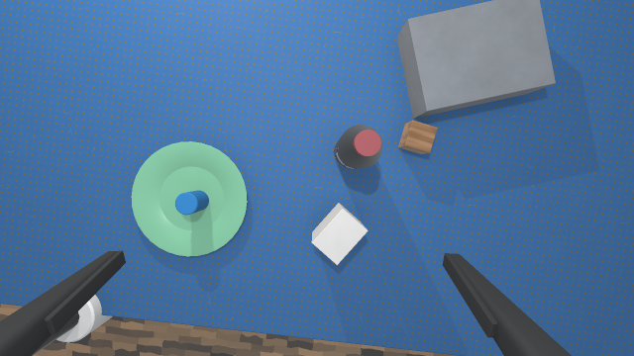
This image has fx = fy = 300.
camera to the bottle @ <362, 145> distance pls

around 34 centimeters

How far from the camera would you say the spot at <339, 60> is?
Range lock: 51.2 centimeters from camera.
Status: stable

51.2 centimeters

